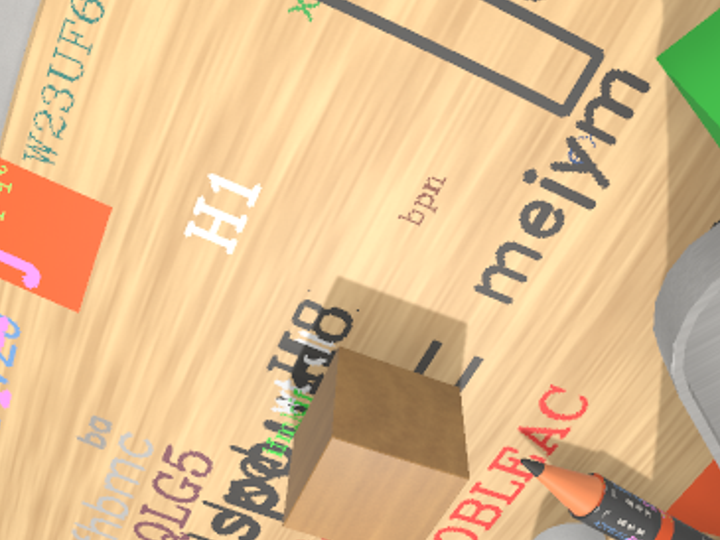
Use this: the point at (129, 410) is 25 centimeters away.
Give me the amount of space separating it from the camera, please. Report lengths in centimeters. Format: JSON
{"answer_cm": 25}
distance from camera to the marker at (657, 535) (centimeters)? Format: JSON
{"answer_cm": 25.3}
